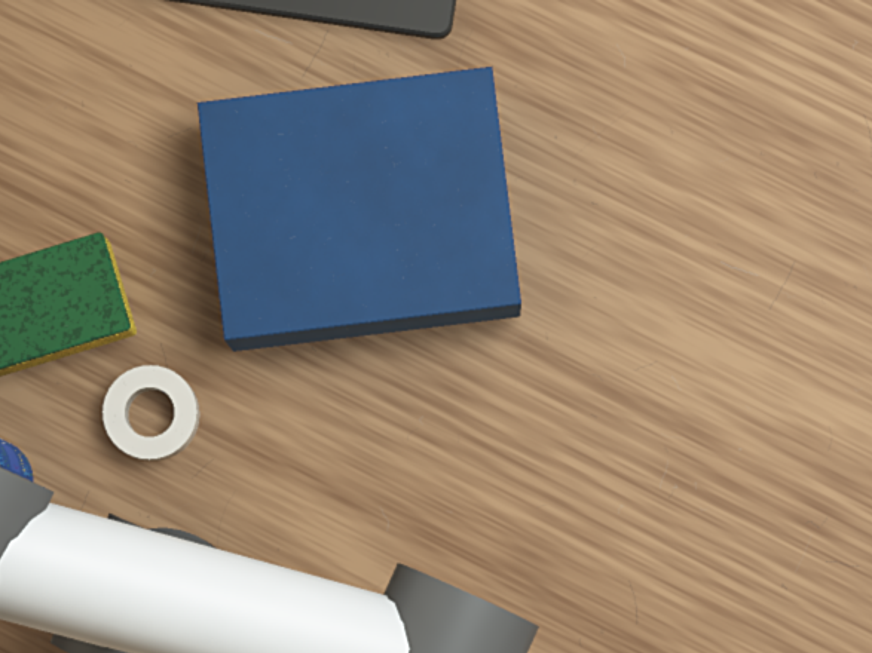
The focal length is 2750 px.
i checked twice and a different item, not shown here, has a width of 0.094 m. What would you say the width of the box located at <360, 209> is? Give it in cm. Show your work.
Distance ≈ 170.3 cm
Endpoints: (212, 227), (507, 191)
Span in the image = √((507 − 212)² + (227 − 191)²) = 297 px
Actual span = distance × span in the image ÷ focal length = 170.3 × 297 ÷ 2750 = 18.4 cm
